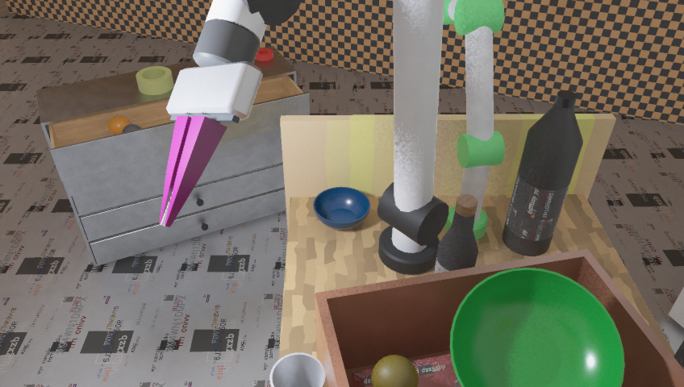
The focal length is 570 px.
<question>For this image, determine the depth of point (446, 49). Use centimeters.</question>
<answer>311.4 cm</answer>
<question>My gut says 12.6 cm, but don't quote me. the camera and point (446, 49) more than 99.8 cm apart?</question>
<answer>yep</answer>
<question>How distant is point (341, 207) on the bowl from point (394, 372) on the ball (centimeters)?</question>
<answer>51.6 cm</answer>
